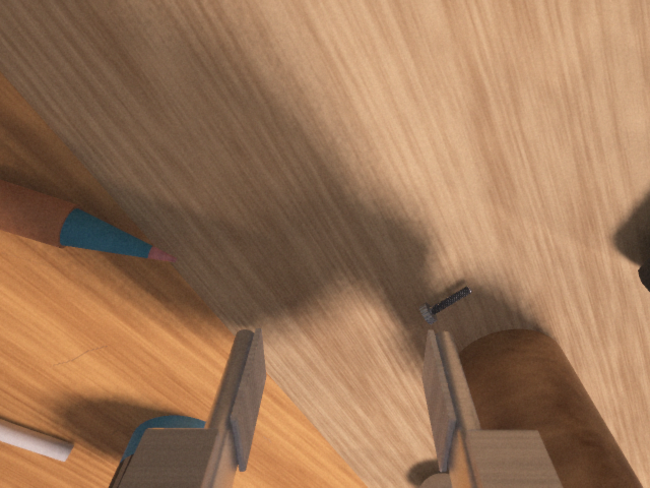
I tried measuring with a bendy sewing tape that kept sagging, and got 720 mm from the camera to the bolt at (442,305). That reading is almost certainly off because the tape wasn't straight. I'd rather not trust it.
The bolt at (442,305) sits 144 mm from the camera.
